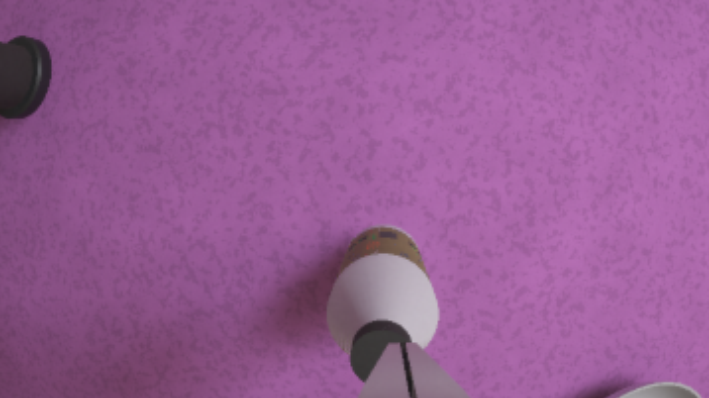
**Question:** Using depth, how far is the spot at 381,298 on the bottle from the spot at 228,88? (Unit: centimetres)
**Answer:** 24.8 cm.

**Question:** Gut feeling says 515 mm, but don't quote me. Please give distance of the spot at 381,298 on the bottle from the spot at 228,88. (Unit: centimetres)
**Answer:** 24.8 cm.

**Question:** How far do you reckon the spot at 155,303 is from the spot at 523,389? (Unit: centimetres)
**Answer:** 37.5 cm.

